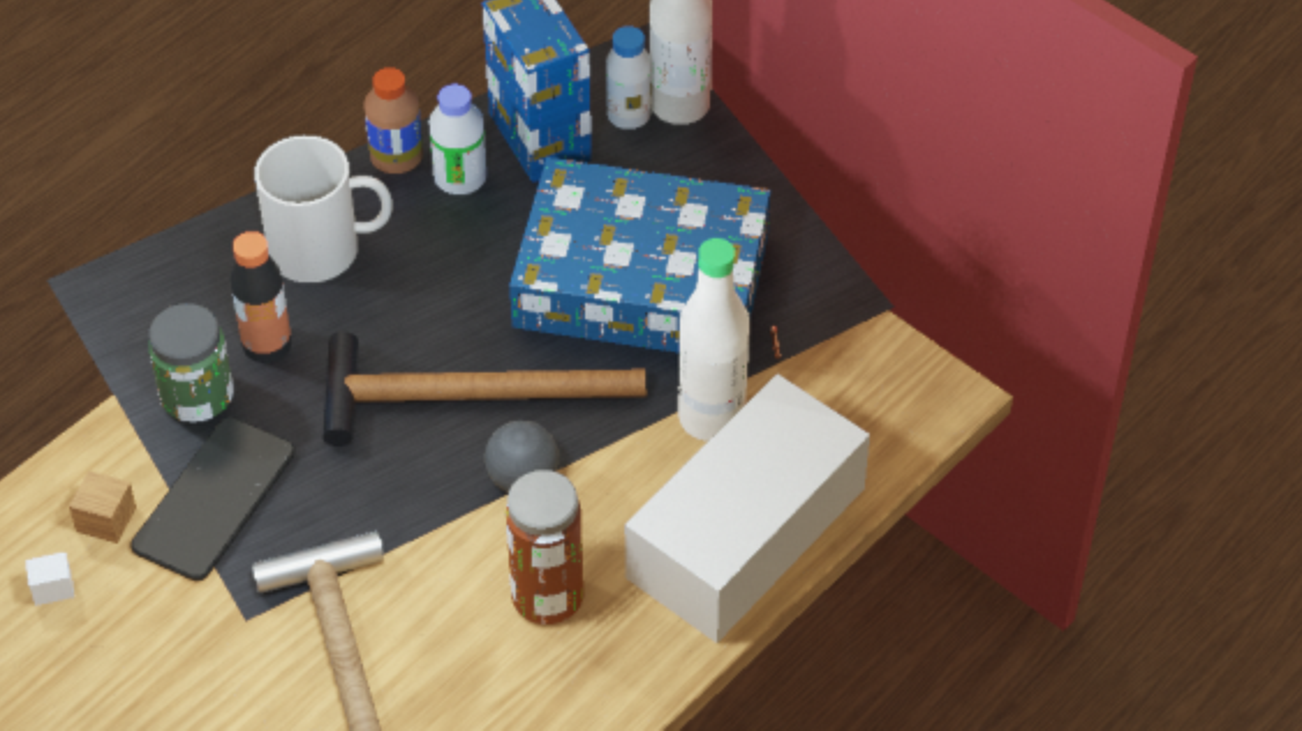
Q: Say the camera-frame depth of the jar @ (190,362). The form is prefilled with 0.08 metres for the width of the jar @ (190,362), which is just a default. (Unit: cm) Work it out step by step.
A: True size ≈ 6.5 cm
Edges: (153, 370), (225, 354)
Apparent size = √((225 − 153)² + (370 − 354)²) = 74 px
Focal length ≈ 2750 px
Depth = focal length × true size / apparent size = 2750 × 6.5 / 74 = 241.6 cm
